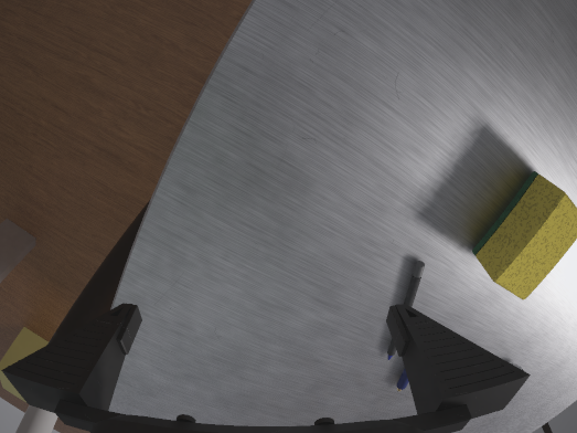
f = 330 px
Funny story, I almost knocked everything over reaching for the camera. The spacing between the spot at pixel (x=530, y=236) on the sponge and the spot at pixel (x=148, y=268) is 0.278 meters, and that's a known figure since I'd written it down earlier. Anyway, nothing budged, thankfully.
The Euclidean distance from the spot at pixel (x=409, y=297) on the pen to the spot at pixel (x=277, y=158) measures 0.149 meters.
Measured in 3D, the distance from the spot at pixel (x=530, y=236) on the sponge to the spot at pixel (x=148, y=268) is 0.278 meters.
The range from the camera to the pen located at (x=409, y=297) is 0.242 meters.
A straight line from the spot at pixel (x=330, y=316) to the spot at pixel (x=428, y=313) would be 0.088 meters long.
